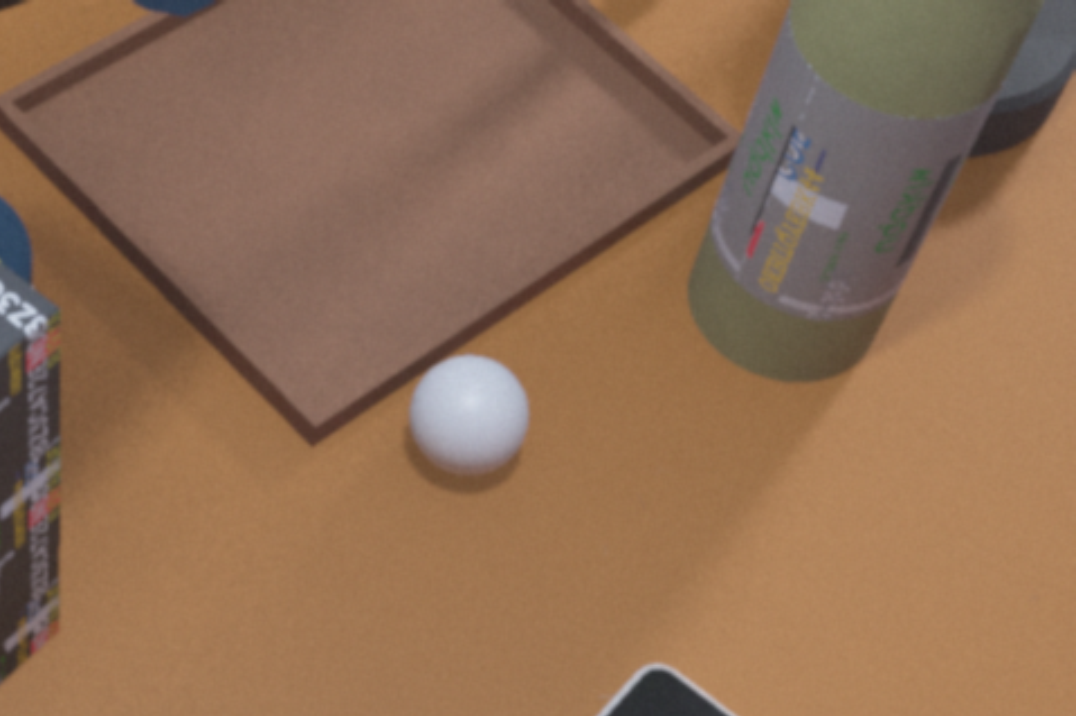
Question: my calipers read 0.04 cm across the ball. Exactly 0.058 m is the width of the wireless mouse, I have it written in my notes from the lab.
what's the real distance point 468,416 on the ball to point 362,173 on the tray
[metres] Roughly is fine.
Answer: 0.15 m.

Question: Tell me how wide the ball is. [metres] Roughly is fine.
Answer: It looks closer to 0.04 m, so I'd double-check that 0.04 cm.

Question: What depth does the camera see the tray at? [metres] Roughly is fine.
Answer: 0.92 m.

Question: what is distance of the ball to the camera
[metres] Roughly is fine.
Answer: 0.82 m.

